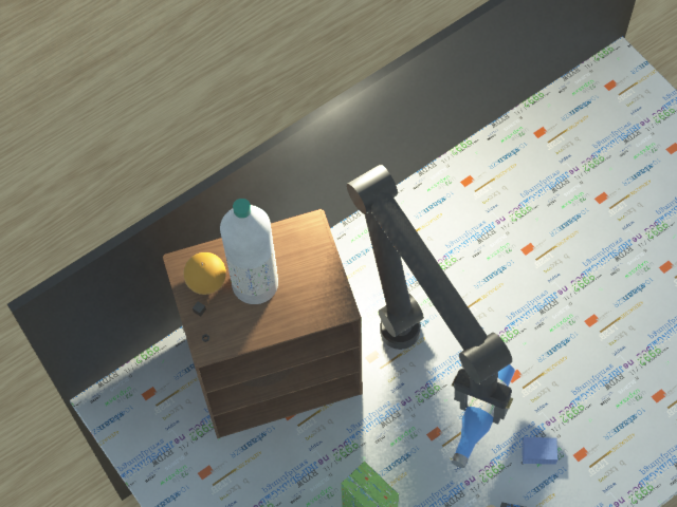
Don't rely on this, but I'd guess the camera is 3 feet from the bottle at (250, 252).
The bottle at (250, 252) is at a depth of 7.8 feet.
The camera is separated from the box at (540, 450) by 9.3 feet.
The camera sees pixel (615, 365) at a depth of 9.7 feet.
